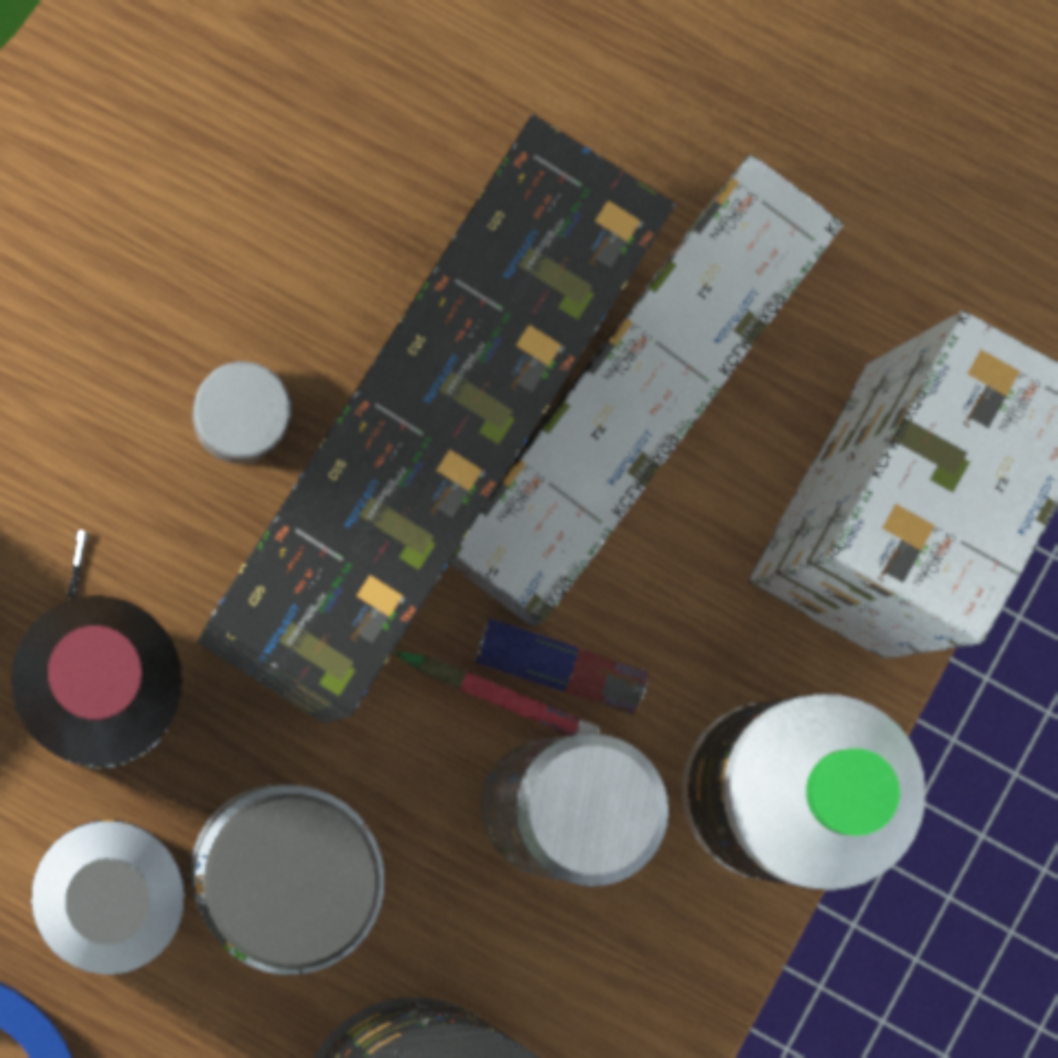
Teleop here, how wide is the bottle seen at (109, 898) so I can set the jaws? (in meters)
Edge to edge, the bottle seen at (109, 898) spans 0.05m.

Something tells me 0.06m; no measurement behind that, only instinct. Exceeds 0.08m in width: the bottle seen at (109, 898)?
nope

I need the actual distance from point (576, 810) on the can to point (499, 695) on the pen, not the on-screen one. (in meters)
The distance from point (576, 810) on the can to point (499, 695) on the pen is 0.13m.

